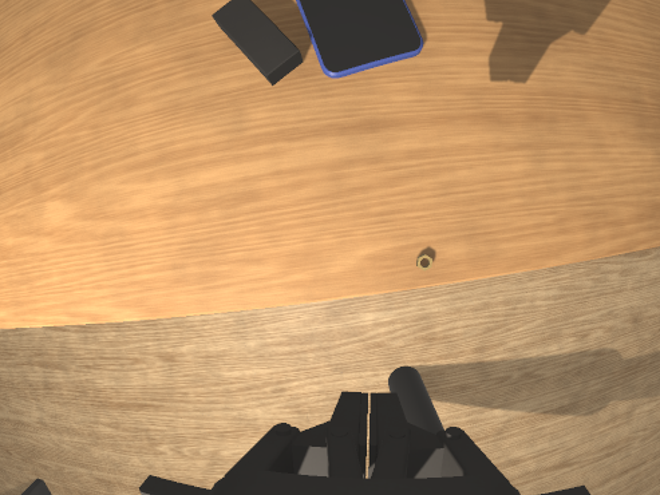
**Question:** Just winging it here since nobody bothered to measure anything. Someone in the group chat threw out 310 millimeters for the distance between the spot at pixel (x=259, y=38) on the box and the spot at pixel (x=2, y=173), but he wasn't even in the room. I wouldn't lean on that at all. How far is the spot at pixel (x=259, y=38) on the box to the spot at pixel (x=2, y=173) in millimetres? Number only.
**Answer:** 276

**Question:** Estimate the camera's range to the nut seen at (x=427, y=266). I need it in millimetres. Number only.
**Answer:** 237

